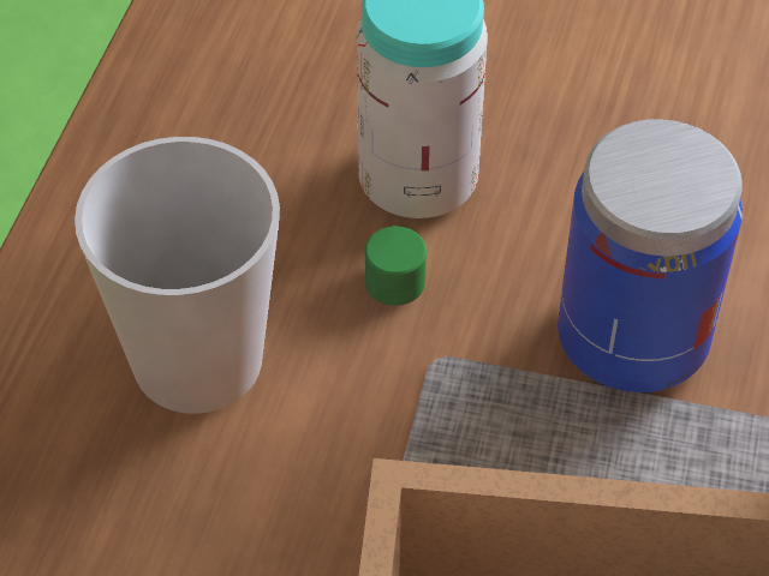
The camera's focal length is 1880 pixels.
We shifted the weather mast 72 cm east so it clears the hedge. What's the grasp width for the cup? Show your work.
Depth ≈ 79.2 cm
Endpoints: (105, 307), (276, 236)
Size in pixels = √((276 − 105)² + (307 − 236)²) = 185 px
True size = depth × size in pixels / focal length = 79.2 × 185 / 1880 = 7.8 cm
